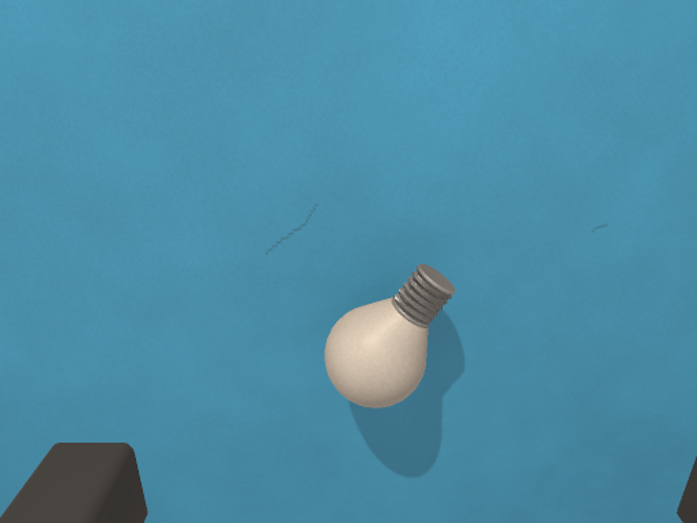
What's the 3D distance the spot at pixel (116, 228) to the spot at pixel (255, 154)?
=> Straight-line distance, the spot at pixel (116, 228) to the spot at pixel (255, 154): 4.2 cm.
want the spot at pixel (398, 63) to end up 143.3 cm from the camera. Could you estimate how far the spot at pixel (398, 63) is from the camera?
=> The spot at pixel (398, 63) has a depth from the camera of 11.8 cm.
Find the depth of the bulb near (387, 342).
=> The distance from the camera to the bulb near (387, 342) is 12.4 cm.
